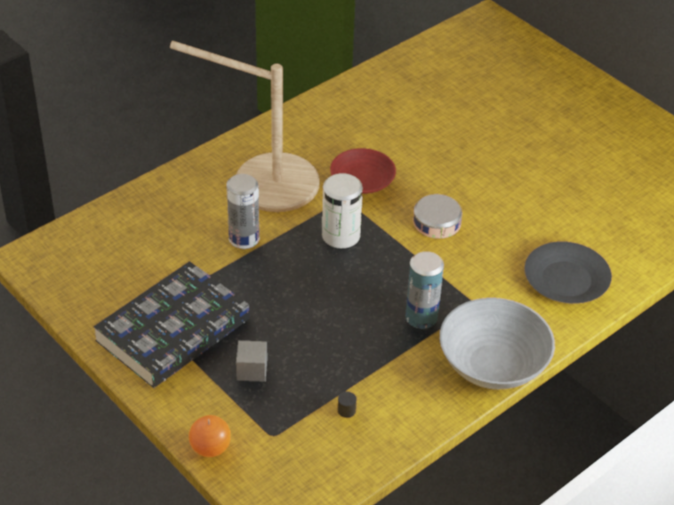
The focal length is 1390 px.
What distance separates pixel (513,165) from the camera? Roughly 8.5 ft.
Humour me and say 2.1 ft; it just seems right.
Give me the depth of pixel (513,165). Roughly 8.5 ft.
